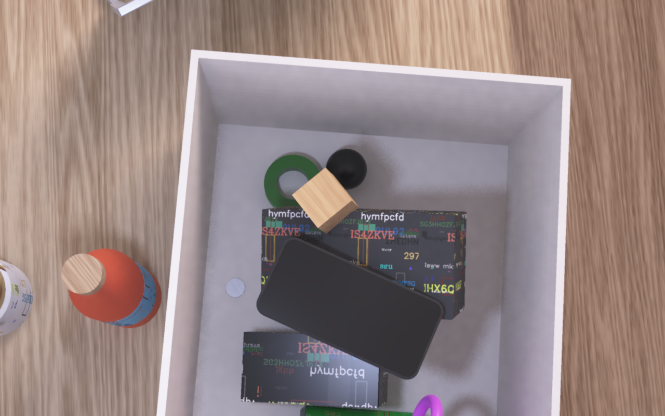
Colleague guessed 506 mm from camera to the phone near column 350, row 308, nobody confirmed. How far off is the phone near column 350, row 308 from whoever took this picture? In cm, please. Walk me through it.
Actual span ~ 14.2 cm
Opposite edges: (270, 271), (429, 344)
Apparent span = sqrt((429 - 270)**2 + (344 - 271)**2) = 175 px
Focal length ~ 1050 px
Depth = focal length * actual span / apparent span = 1050 * 14.2 / 175 = 85.2 cm
